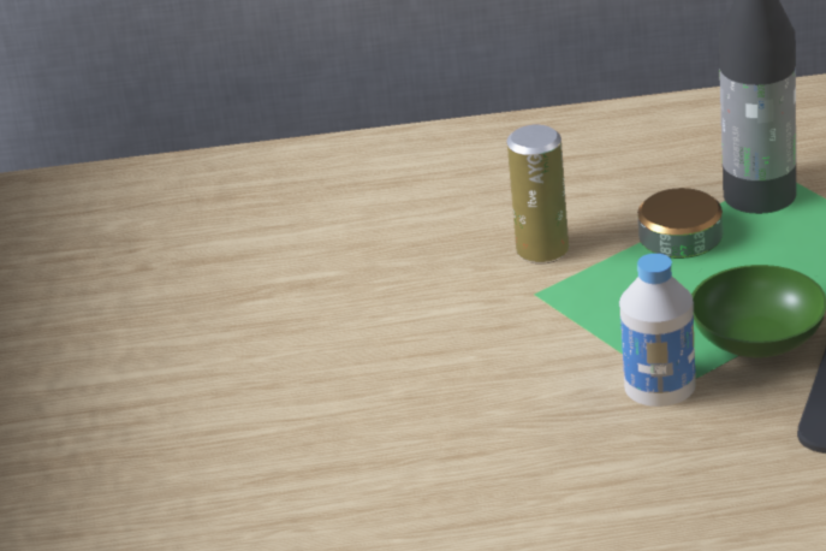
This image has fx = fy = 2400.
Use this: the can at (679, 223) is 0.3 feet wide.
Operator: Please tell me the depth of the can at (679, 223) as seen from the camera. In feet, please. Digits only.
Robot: 8.7
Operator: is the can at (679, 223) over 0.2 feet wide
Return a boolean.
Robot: true
